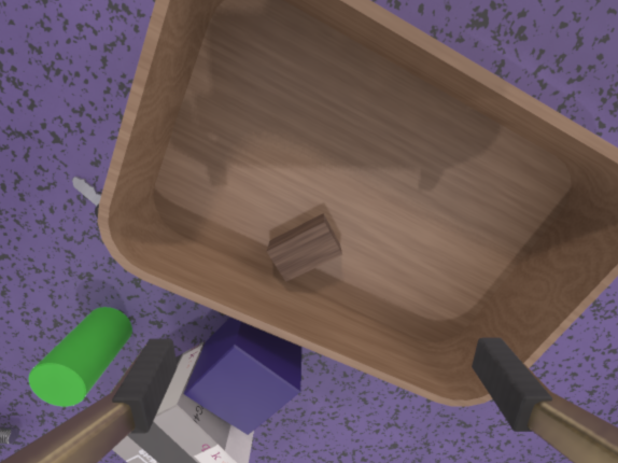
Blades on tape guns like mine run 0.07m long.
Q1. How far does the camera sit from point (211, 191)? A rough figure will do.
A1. 0.2m

